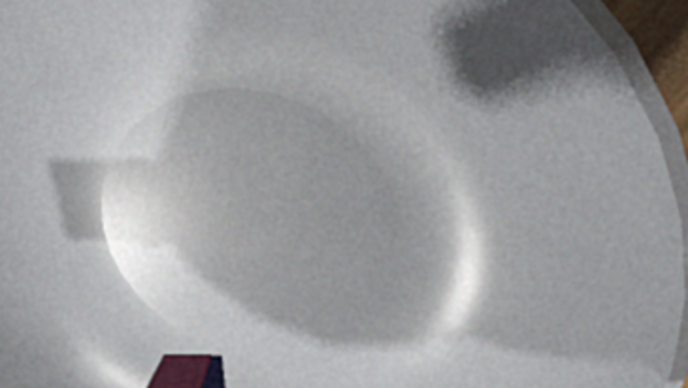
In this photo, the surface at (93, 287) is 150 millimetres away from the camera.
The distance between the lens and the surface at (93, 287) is 150 millimetres.
